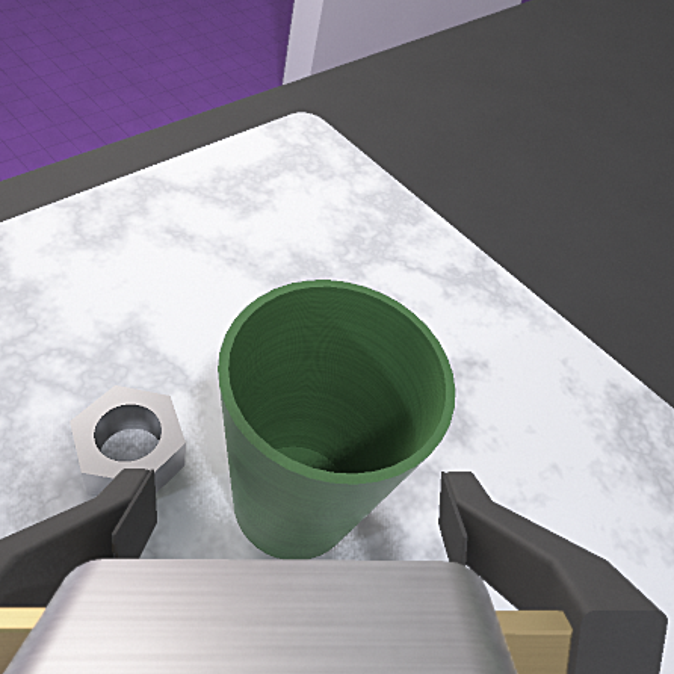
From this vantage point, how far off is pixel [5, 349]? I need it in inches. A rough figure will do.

11 inches

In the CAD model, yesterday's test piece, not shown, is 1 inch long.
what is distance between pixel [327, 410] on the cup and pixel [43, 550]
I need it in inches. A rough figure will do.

5 inches

